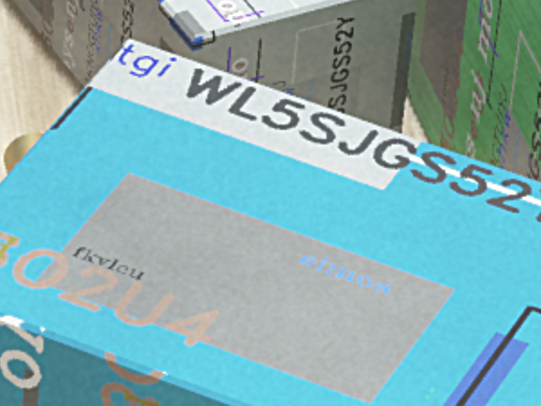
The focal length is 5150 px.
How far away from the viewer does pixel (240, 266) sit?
About 81.1 cm.
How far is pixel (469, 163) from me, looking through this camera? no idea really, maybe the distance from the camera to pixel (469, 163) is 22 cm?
About 83.7 cm.
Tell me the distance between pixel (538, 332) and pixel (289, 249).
About 4.2 cm.
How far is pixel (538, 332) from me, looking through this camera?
About 80.4 cm.
